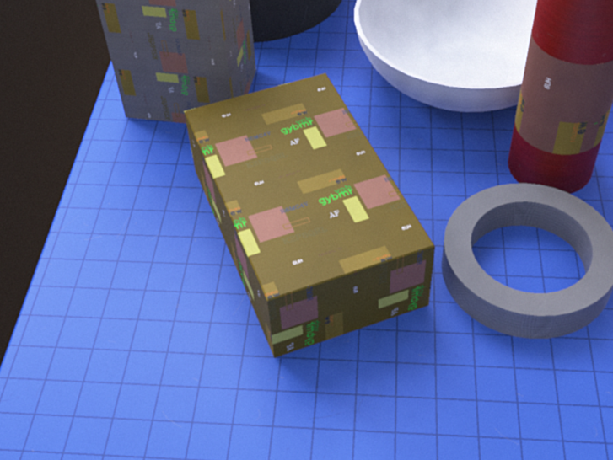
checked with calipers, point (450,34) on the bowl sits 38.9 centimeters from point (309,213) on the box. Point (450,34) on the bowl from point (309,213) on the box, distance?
Straight line: 38.9 centimeters.
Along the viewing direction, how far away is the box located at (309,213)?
Depth: 75.1 centimeters.
